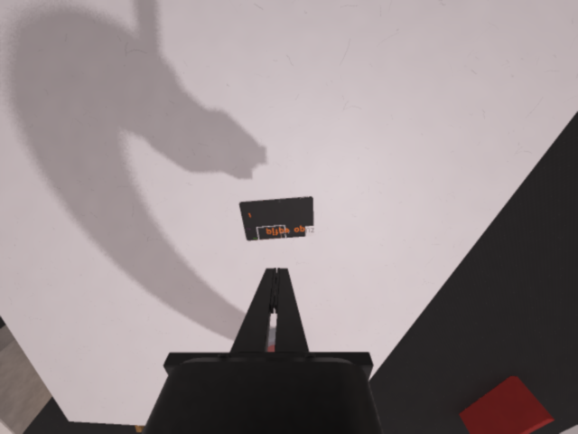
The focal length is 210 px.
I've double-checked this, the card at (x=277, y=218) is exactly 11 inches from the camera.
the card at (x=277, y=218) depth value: 11 inches
